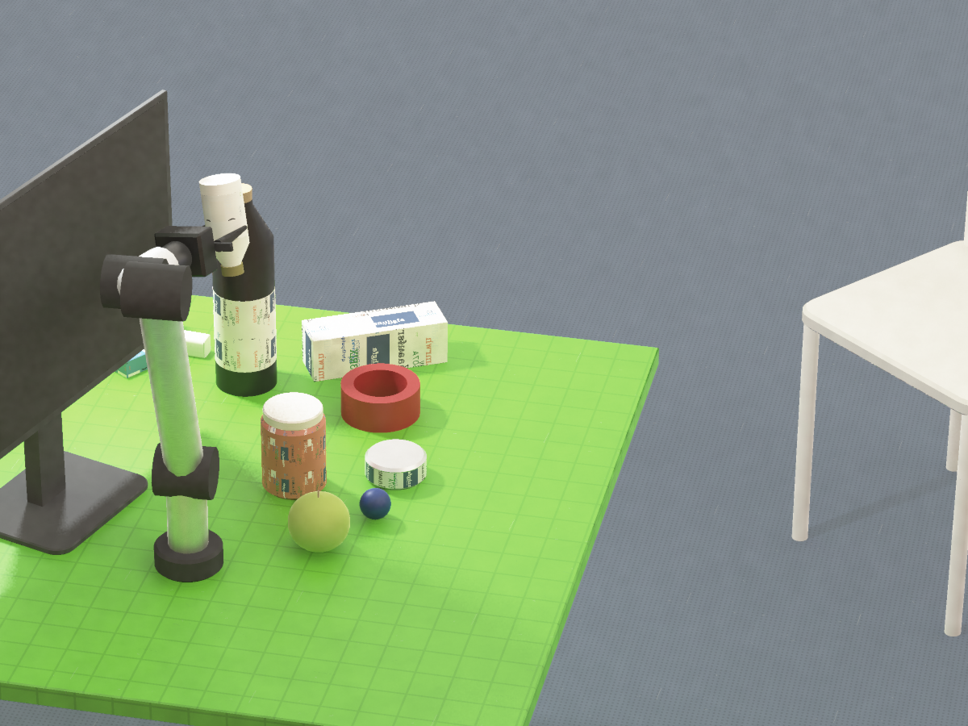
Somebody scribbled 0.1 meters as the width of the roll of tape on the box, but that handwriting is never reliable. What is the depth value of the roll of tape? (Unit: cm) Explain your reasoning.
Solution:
Real span ≈ 11.0 cm
Edge pixels: (341, 398), (419, 398)
Span in the image = 419 − 341 = 78 px
Focal length ≈ 3800 px
Depth = focal length × real span ÷ span in the image = 3800 × 11.0 ÷ 78 = 535.9 cm
